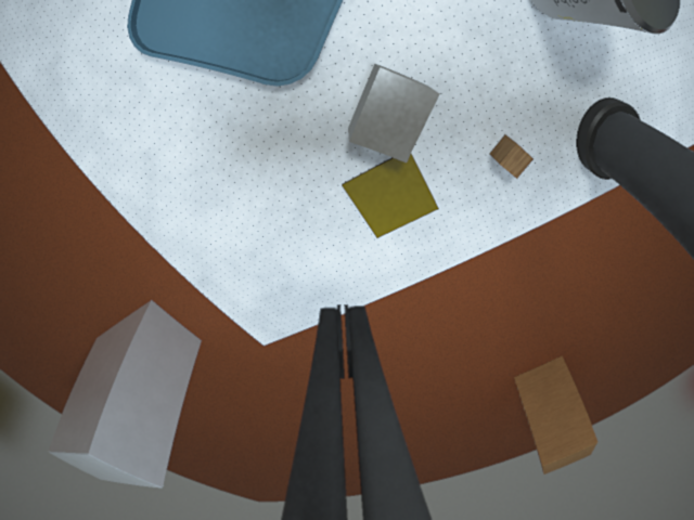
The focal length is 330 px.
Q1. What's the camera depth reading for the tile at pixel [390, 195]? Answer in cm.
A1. 31.1 centimeters.

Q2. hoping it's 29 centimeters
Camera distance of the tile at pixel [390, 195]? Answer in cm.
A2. 31.1 centimeters.

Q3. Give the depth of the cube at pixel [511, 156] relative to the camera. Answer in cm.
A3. 26.1 centimeters.

